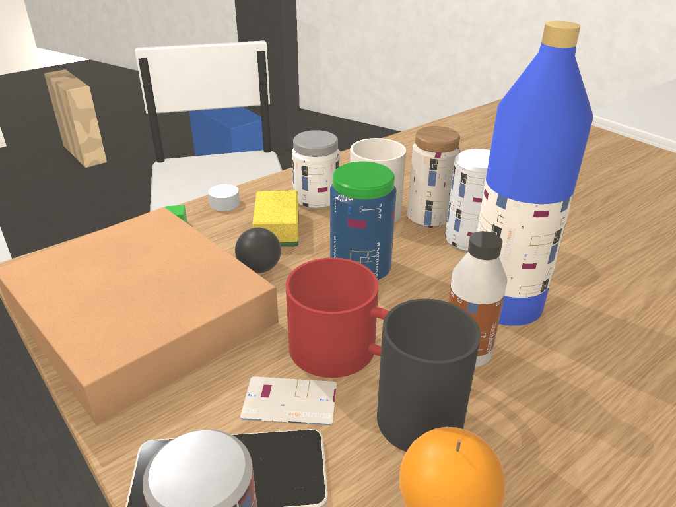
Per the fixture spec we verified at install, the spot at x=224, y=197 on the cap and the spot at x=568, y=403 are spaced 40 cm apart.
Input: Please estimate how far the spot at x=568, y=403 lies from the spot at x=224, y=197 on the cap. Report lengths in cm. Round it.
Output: 40 cm
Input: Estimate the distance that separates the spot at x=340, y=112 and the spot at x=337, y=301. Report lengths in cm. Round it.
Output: 239 cm
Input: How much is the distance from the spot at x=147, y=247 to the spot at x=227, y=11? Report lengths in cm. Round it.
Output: 262 cm
